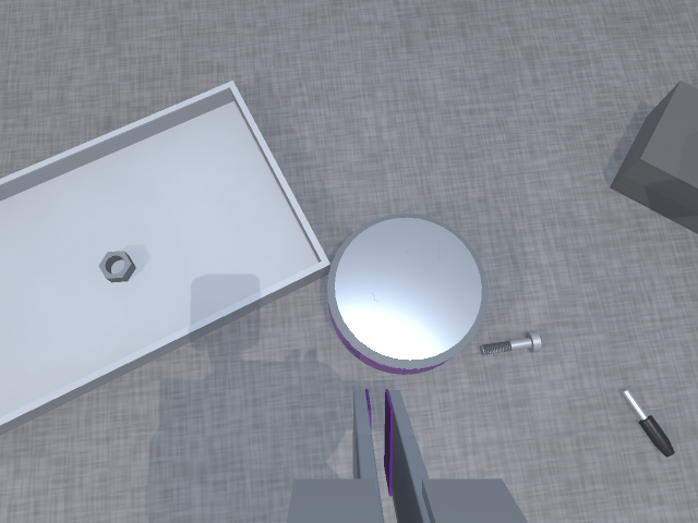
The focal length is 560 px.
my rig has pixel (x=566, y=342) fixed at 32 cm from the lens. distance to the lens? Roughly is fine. 32 cm
